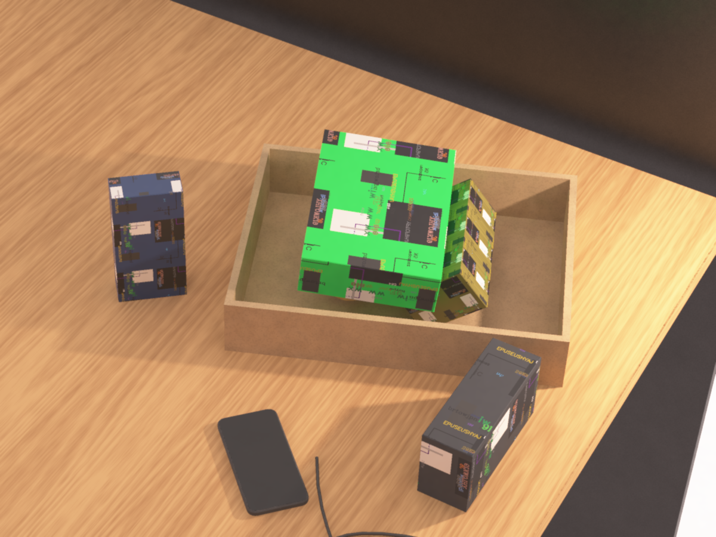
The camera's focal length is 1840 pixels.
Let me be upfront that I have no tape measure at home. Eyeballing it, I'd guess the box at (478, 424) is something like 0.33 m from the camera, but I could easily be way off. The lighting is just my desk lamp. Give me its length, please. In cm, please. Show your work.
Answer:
Depth ≈ 203.8 cm
Edge pixels: (429, 495), (526, 351)
Size in pixels = √((526 − 429)² + (495 − 351)²) = 174 px
Actual size = depth × size in pixels / focal length = 203.8 × 174 / 1840 = 19.3 cm
